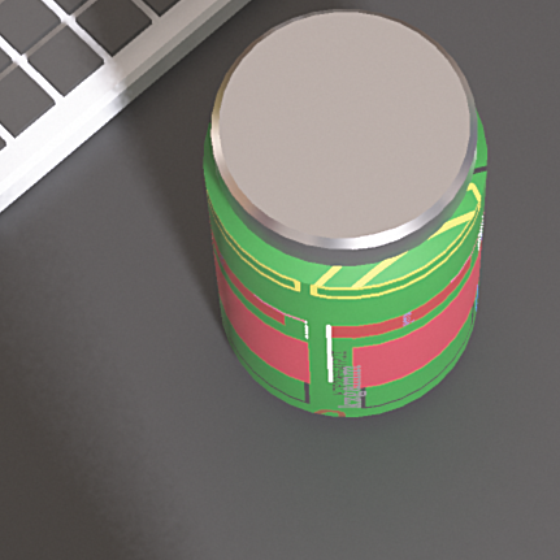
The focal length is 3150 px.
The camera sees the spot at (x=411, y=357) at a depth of 85.6 cm.
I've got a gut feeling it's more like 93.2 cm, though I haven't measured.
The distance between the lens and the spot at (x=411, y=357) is 85.6 cm.
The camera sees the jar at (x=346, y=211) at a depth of 78.6 cm.
